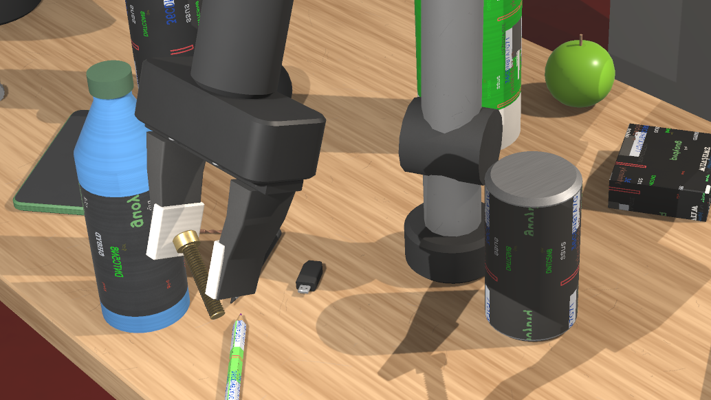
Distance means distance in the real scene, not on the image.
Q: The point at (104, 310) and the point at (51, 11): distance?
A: Measured in 3D, the distance from the point at (104, 310) to the point at (51, 11) is 0.523 meters.
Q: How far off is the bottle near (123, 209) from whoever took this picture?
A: Measured from the camera, the bottle near (123, 209) is 1.035 meters away.
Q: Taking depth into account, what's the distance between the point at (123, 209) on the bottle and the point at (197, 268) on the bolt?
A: Measured in 3D, the distance from the point at (123, 209) on the bottle to the point at (197, 268) on the bolt is 0.309 meters.
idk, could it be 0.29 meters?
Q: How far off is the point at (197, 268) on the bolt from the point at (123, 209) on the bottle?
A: The vector from the point at (123, 209) on the bottle to the point at (197, 268) on the bolt has a length of 0.309 meters.
